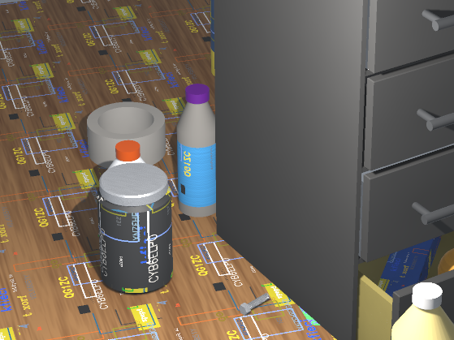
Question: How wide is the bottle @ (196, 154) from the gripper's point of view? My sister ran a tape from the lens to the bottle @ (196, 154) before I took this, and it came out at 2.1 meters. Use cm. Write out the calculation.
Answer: Depth = 210.0 cm (from the question)
Opposite edges: (177, 150), (214, 150)
Apparent span = 214 - 177 = 37 px
Focal length: about 1690 px
True span = depth * apparent span / focal length = 210.0 * 37 / 1690 = 4.6 cm
